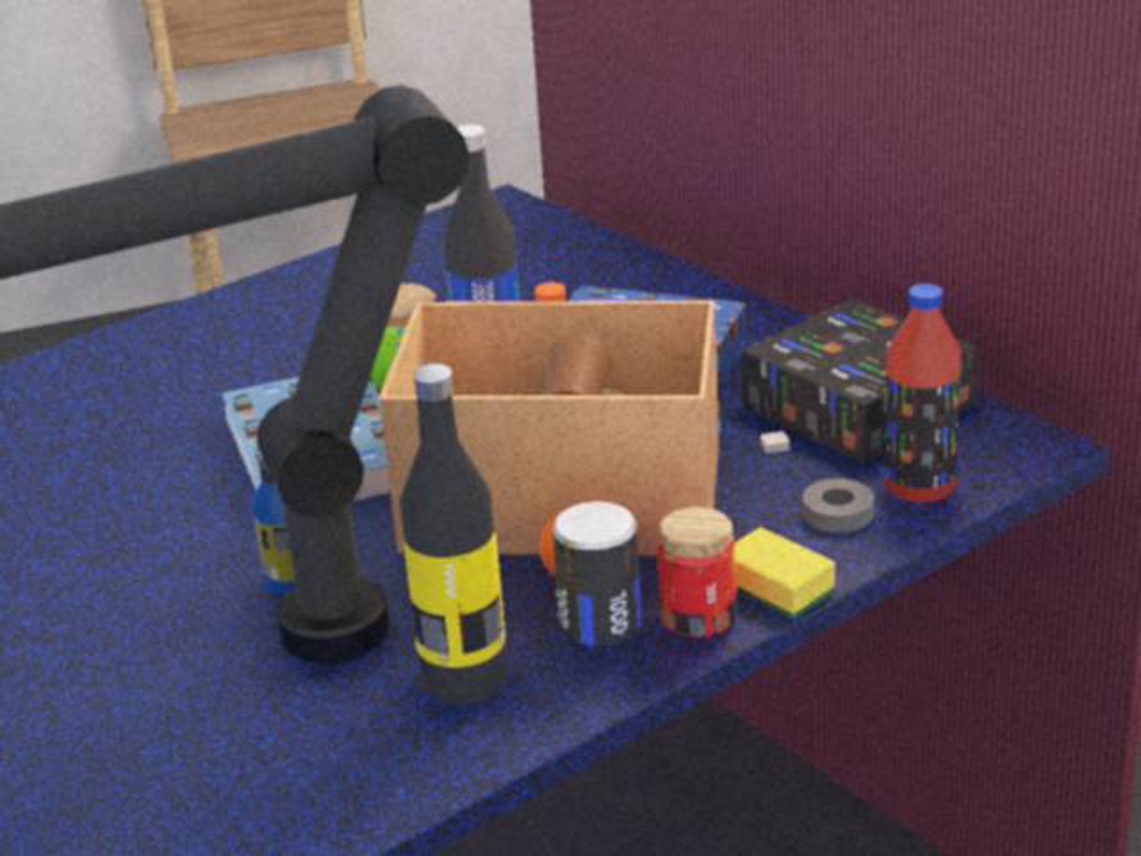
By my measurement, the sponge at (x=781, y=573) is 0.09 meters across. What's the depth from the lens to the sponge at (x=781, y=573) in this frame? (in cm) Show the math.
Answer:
Physical size = 9.0 cm (from the question)
Opposite edges: (735, 552), (825, 596)
Size in the image = sqrt((825 - 735)**2 + (596 - 552)**2) = 100 px
Focal length ~ 1970 px
Depth = focal length * physical size / size in the image = 1970 * 9.0 / 100 = 177.3 cm
